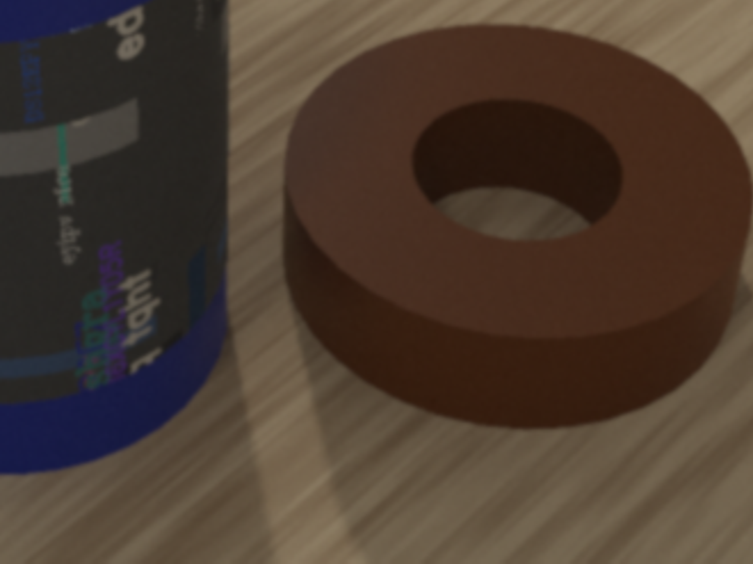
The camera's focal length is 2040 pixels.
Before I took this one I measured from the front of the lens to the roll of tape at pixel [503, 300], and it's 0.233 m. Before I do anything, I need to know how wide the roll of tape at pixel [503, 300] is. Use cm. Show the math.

Depth = 23.3 cm (from the question)
Opposite edges: (284, 188), (741, 264)
Apparent span = sqrt((741 - 284)^2 + (264 - 188)^2) = 463 px
Actual span = depth * apparent span / focal length = 23.3 * 463 / 2040 = 5.3 cm
